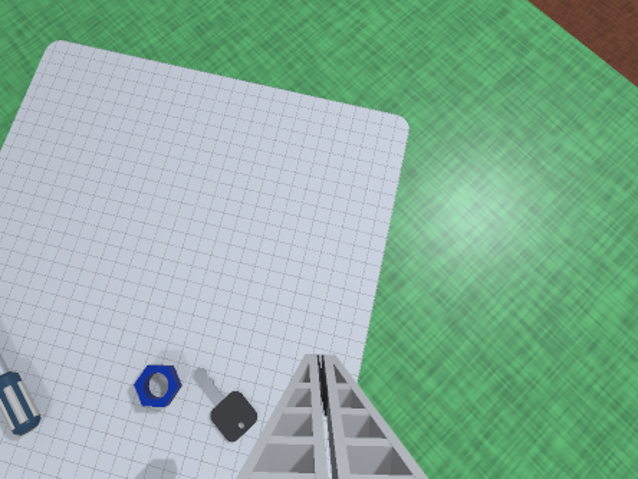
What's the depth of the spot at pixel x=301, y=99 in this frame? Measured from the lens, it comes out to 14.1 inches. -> 14.1 inches
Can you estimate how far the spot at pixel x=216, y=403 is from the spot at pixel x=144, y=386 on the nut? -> 1.8 inches
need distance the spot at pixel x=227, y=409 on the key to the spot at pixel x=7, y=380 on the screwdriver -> 5.5 inches
